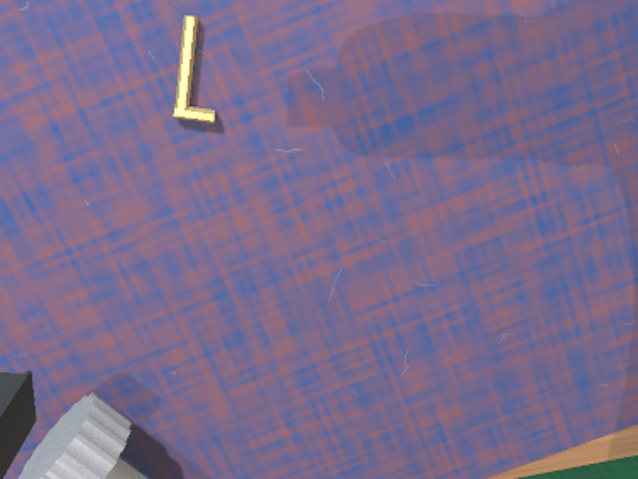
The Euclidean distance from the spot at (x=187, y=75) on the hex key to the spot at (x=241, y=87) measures 2.1 cm.
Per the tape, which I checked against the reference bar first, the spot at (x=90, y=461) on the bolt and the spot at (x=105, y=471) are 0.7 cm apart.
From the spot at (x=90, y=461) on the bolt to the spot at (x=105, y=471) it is 0.7 cm.
